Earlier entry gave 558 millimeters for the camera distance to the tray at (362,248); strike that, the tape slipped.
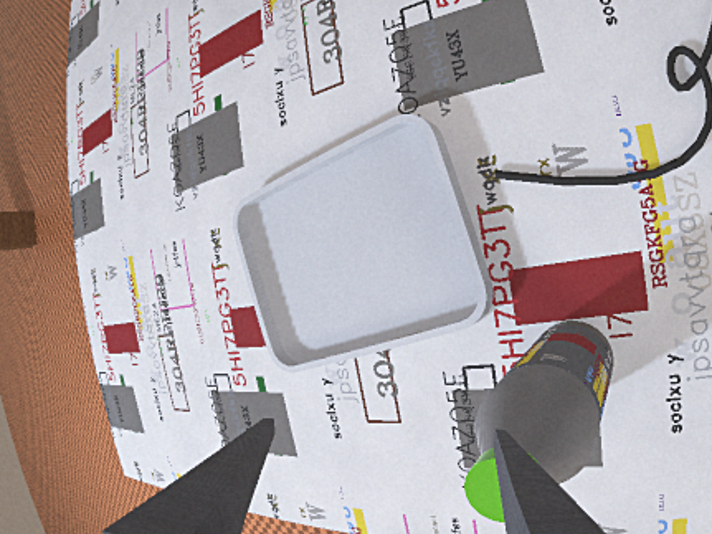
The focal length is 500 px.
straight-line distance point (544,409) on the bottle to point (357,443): 283 millimeters.
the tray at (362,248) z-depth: 424 millimeters.
